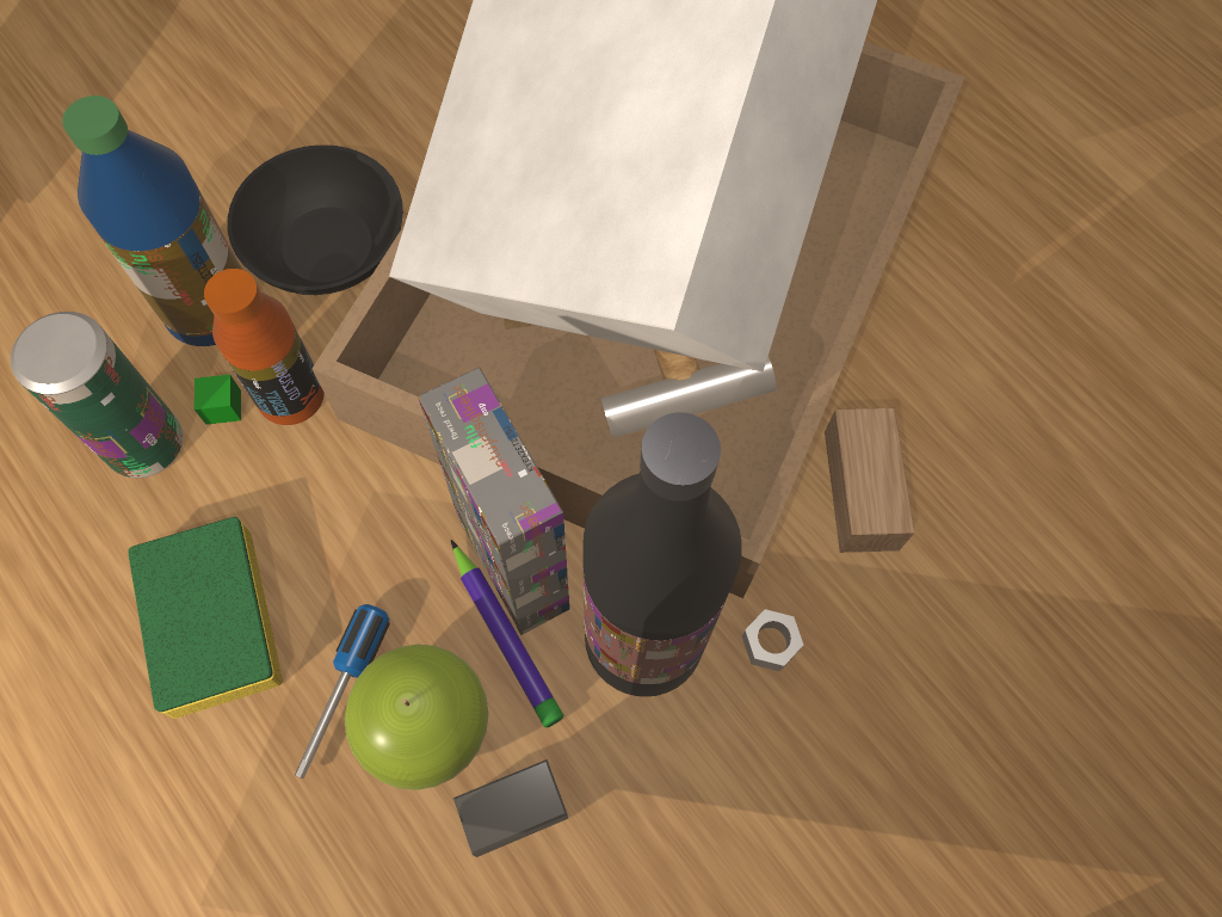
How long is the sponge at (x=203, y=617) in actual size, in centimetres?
11
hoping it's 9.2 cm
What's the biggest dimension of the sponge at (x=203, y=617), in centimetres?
11
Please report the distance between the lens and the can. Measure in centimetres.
61.9
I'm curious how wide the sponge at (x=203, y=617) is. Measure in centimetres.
7.4
